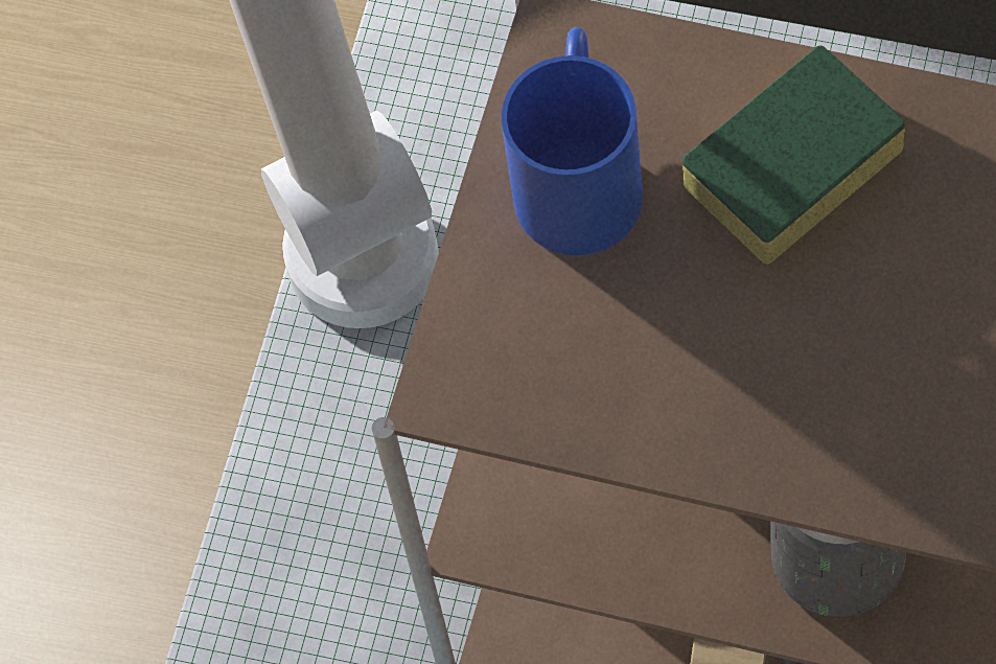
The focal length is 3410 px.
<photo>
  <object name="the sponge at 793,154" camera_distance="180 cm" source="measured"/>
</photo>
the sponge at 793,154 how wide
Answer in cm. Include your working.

Distance ≈ 180.0 cm (as stated)
Edge pixels: (750, 101), (838, 205)
Size in the image = √((838 − 750)² + (205 − 101)²) = 136 px
Actual size = distance × size in the image / focal length = 180.0 × 136 / 3410 = 7.2 cm
